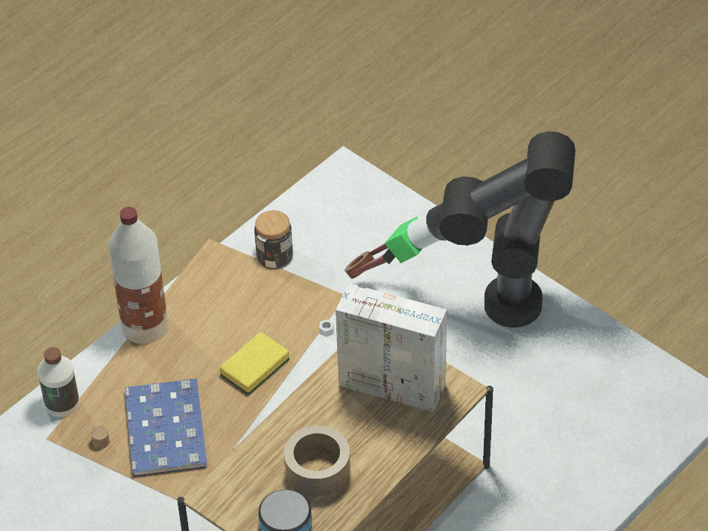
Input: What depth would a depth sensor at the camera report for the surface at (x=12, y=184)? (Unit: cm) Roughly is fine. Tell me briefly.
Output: Maybe 552 centimeters.
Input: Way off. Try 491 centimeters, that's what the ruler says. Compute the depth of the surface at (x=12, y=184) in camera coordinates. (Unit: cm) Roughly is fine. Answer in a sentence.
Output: You said it's 491 centimeters.
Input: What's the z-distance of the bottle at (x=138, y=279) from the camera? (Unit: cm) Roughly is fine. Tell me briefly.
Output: Depth: 338 centimeters.
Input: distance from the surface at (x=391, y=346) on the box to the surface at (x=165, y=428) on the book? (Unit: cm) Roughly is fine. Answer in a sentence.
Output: It comes to 49 centimeters.
